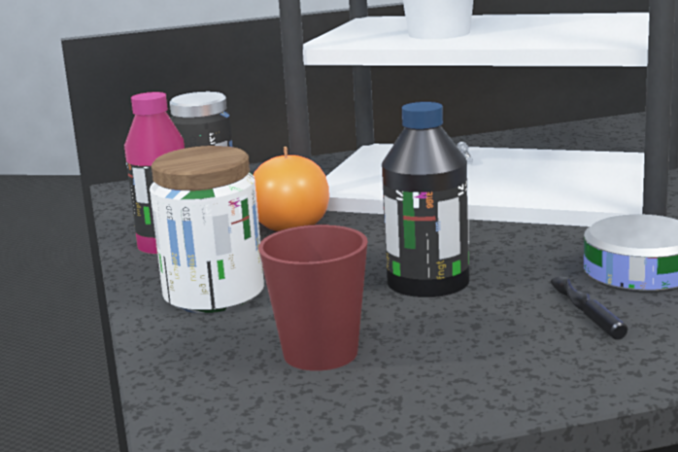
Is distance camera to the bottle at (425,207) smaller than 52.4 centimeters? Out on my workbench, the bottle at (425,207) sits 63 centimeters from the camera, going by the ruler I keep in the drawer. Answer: No.
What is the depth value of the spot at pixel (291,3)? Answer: 76.5 centimeters.
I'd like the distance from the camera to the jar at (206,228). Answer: 62.3 centimeters.
